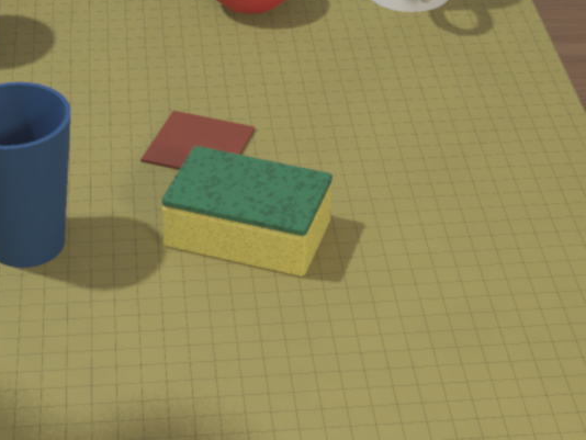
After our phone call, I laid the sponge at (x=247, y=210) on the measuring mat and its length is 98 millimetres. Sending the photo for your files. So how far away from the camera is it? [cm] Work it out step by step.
Actual span ≈ 9.8 cm (as stated)
Opposite edges: (166, 191), (326, 226)
Apparent span = √((326 - 166)² + (226 - 191)²) = 164 px
Focal length ≈ 1470 px
Depth = focal length × actual span / apparent span = 1470 × 9.8 / 164 = 87.8 cm
